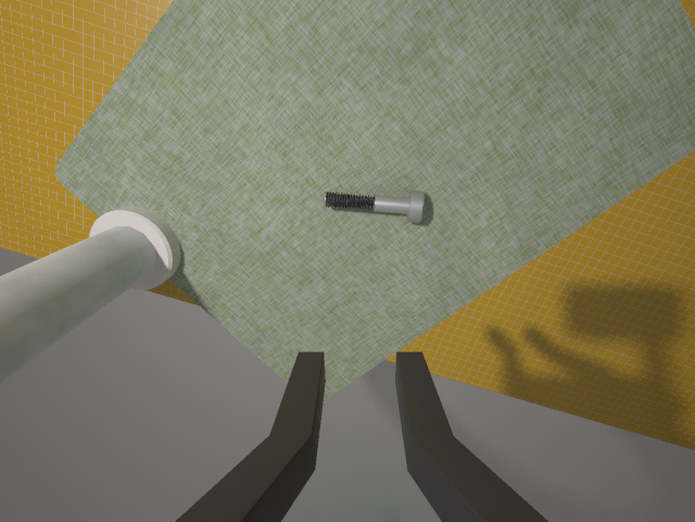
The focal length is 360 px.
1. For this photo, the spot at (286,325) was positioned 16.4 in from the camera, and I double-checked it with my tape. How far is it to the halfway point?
8.2 in
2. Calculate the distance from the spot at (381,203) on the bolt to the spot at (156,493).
90.3 in
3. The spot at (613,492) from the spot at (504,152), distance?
82.2 in
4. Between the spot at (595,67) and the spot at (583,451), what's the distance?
72.4 in
